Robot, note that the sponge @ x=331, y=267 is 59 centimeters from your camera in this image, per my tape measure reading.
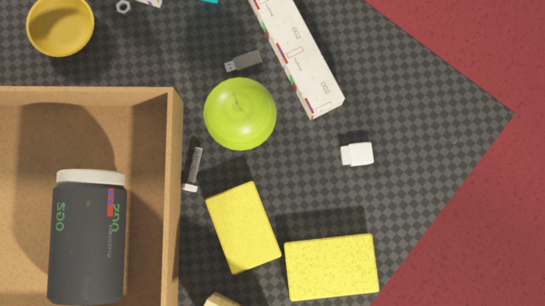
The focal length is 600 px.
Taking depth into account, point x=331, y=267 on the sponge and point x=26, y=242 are 31 centimeters apart.
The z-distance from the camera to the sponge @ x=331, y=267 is 59 centimeters.
